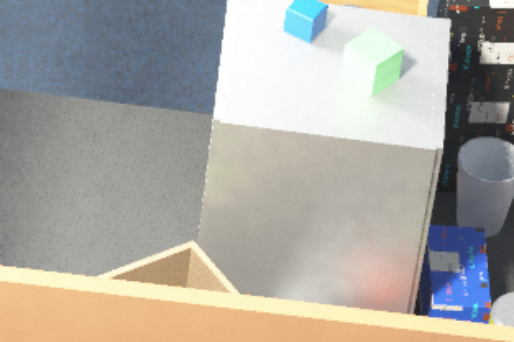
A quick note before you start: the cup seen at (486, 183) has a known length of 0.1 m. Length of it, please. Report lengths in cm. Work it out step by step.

True span ~ 10.0 cm (from the question)
There's nothing to calculate: the length is 10.0 cm.
